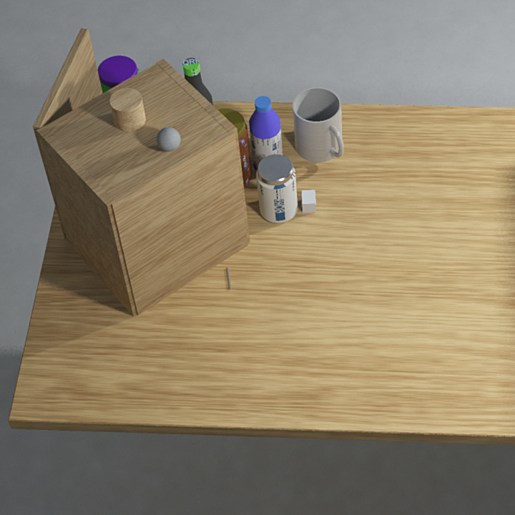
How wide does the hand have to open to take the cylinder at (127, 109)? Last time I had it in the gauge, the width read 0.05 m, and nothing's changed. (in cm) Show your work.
Actual size = 5.0 cm, as given
Answer: 5.0 cm
